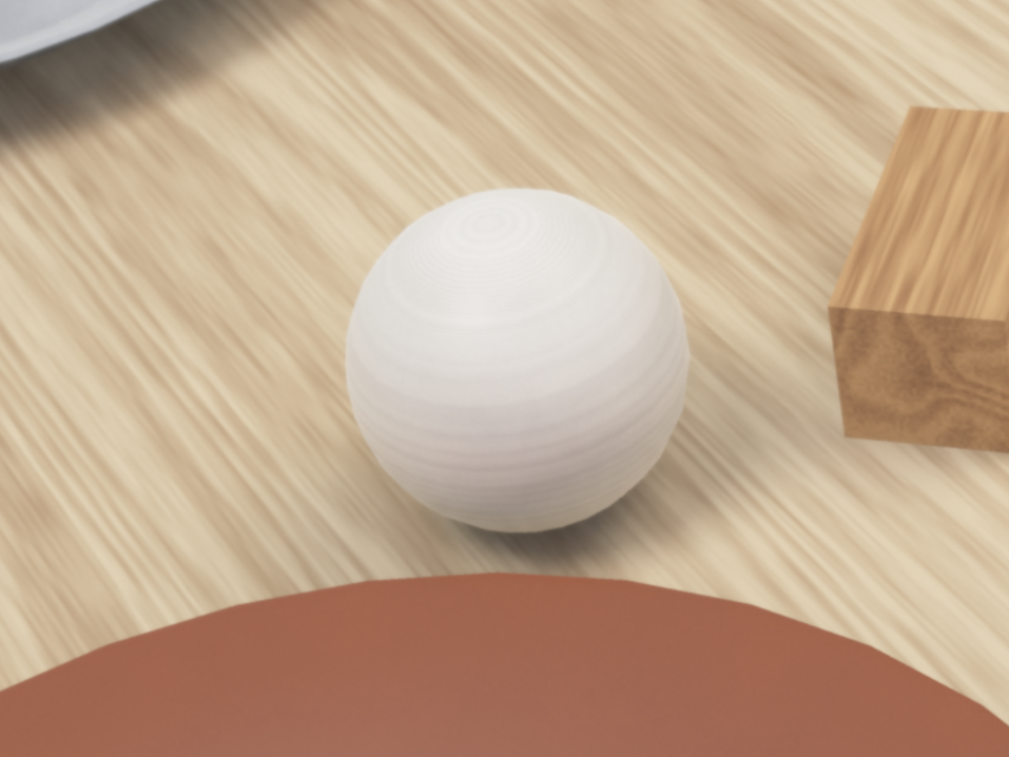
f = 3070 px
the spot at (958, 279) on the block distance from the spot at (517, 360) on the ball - 77 millimeters
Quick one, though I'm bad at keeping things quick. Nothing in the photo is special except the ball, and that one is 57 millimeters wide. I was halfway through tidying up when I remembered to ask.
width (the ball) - 57 millimeters
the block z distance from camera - 522 millimeters
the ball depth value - 494 millimeters
